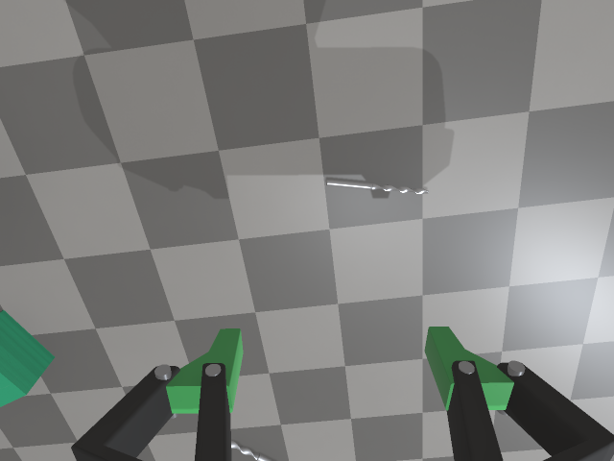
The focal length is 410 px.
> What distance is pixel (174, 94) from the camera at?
0.181 meters.
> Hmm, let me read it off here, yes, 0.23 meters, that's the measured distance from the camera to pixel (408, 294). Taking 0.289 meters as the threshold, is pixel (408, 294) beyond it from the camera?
No.
